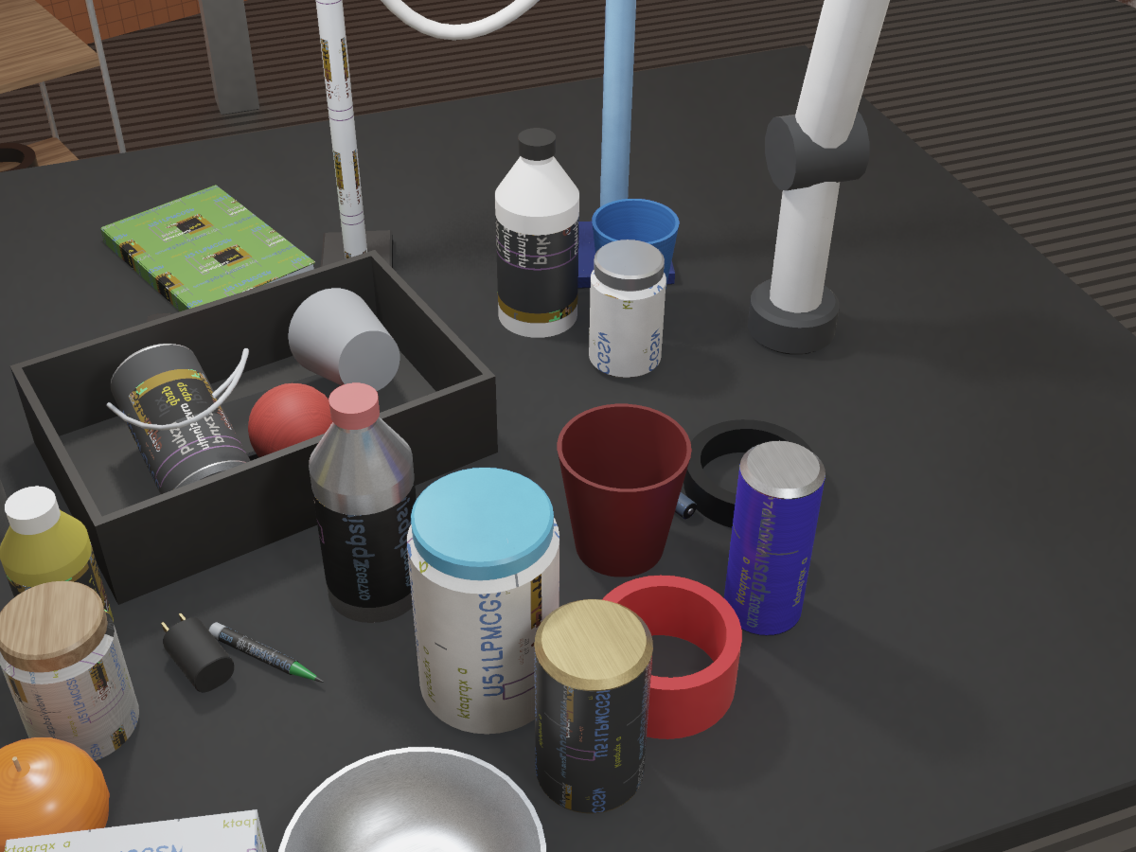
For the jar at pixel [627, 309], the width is 2.3 inches.
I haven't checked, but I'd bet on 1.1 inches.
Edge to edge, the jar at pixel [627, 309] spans 2.3 inches.
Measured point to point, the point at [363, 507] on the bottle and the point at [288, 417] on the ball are 6.4 inches apart.
